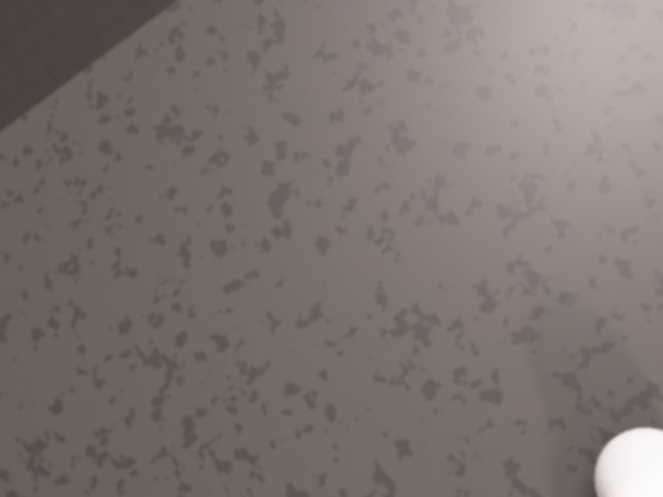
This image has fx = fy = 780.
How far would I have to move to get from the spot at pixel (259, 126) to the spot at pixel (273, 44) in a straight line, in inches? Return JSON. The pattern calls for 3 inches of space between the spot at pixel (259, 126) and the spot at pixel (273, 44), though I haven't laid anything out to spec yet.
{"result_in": 1.3}
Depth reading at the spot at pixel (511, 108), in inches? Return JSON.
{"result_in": 10.9}
